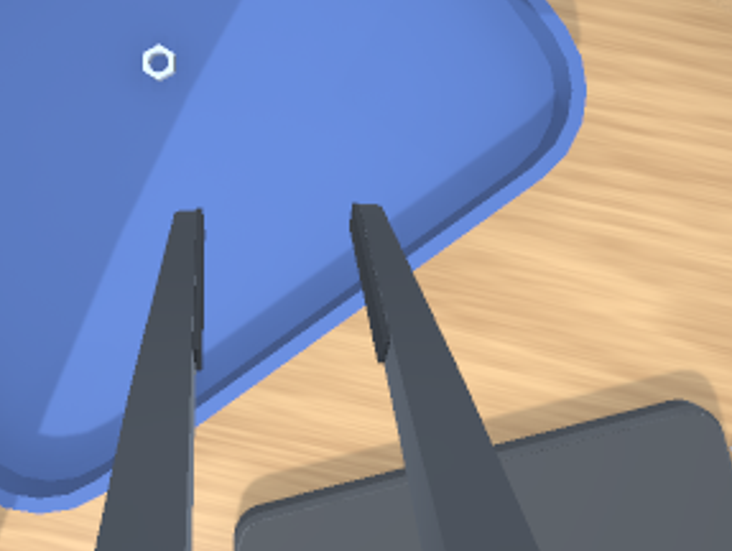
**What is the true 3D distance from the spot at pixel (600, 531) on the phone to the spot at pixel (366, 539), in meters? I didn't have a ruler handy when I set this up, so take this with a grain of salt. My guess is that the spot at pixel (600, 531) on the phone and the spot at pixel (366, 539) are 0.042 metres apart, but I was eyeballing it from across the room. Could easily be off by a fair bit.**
0.071 m

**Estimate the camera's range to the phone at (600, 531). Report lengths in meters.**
0.234 m

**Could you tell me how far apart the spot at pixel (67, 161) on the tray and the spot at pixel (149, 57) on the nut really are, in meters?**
0.043 m

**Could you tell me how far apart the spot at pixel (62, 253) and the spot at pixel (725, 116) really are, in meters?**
0.218 m

